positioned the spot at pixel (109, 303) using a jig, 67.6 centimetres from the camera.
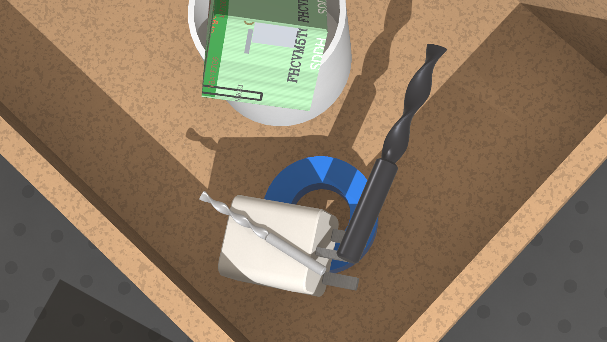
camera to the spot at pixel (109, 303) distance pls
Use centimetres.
67.6 centimetres
